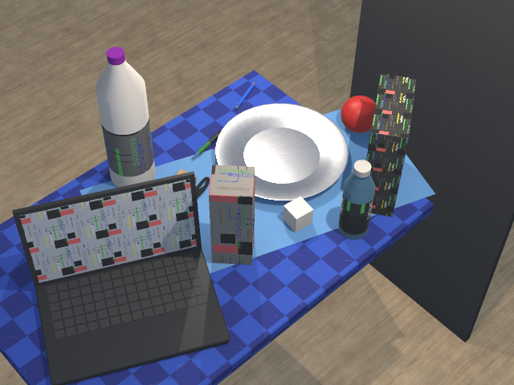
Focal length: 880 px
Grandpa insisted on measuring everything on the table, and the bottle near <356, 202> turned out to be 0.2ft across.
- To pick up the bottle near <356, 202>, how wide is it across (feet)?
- 0.2ft.
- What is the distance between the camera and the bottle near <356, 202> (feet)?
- ~5.7ft.
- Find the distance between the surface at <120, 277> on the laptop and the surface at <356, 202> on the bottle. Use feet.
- ~1.6ft.
